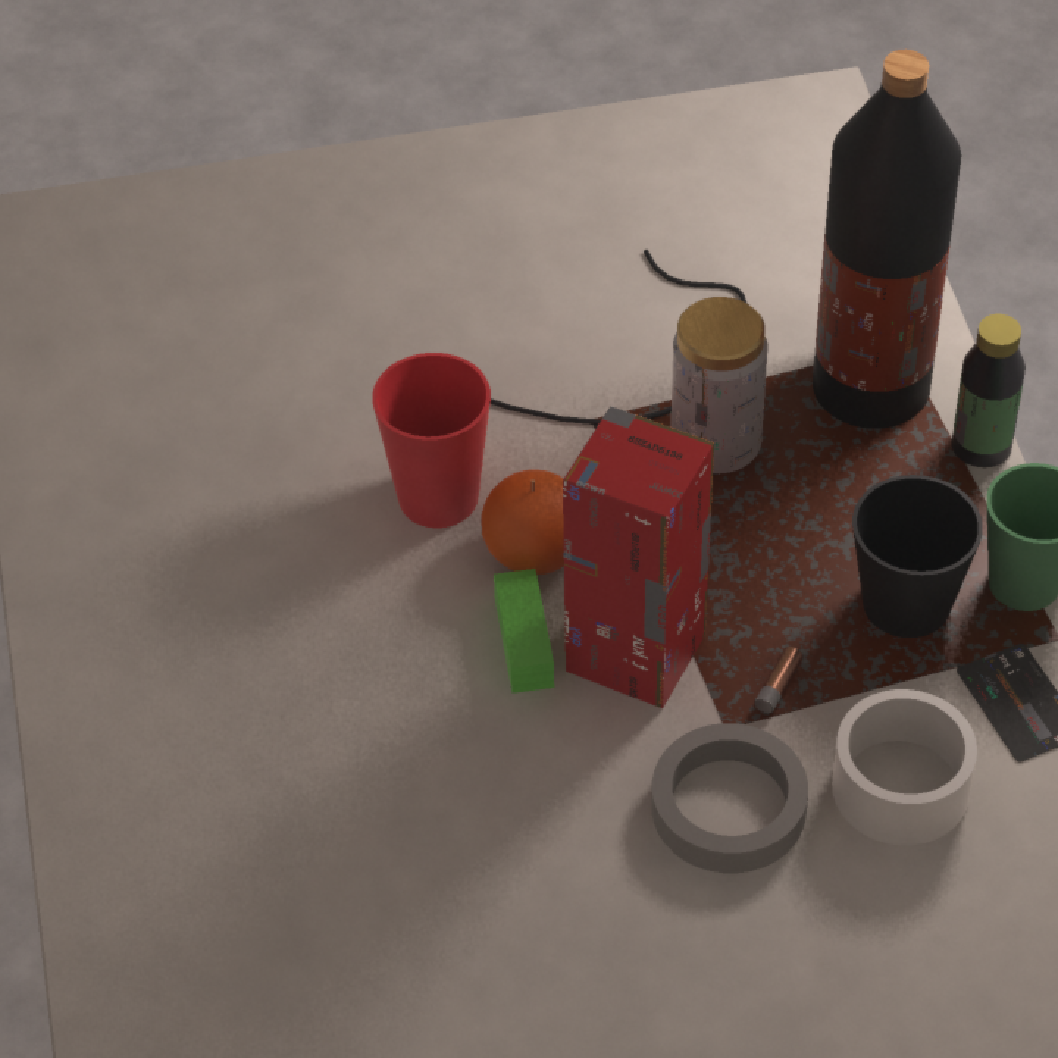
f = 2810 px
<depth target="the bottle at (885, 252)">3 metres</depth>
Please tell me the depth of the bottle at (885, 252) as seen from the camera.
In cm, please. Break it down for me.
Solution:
Depth = 300.0 cm (your figure)
So the depth is 300.0 cm.
